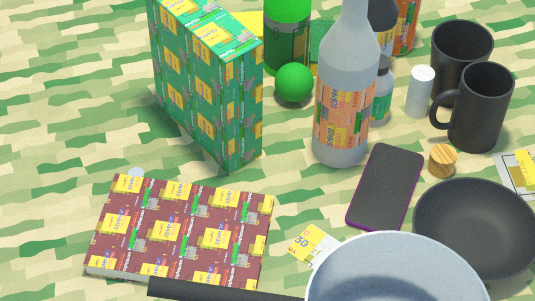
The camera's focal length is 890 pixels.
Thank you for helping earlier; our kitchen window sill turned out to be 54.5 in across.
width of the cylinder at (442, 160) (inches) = 1.4
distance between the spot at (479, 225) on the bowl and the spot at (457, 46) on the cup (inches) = 11
